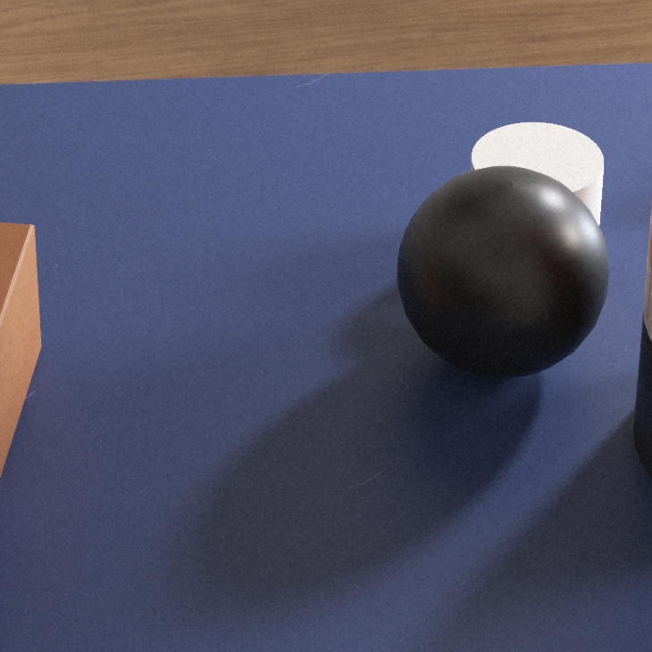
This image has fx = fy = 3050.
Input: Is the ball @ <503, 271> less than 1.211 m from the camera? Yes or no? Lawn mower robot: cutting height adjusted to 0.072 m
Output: Yes.
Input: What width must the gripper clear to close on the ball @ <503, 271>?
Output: About 0.056 m.
